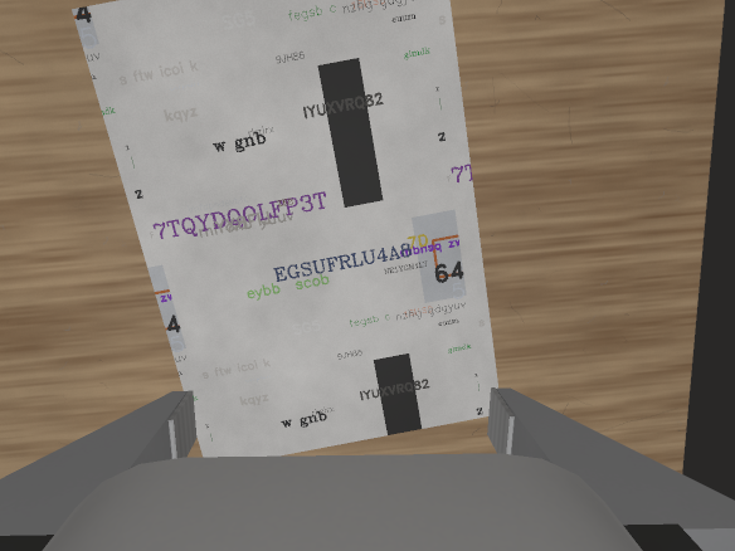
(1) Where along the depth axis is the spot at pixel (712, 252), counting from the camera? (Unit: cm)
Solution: 63.3 centimeters
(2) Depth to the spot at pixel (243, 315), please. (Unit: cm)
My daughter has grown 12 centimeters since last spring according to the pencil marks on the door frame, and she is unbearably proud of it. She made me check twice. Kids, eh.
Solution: 30.1 centimeters
